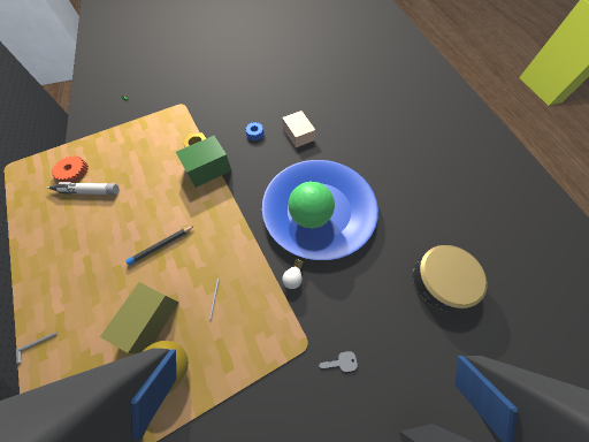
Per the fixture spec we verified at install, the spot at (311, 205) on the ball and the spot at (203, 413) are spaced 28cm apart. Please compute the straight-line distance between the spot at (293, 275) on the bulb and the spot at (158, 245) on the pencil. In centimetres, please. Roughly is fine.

21

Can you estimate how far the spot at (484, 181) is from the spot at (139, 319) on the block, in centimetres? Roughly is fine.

56

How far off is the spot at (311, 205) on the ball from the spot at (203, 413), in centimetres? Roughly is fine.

28

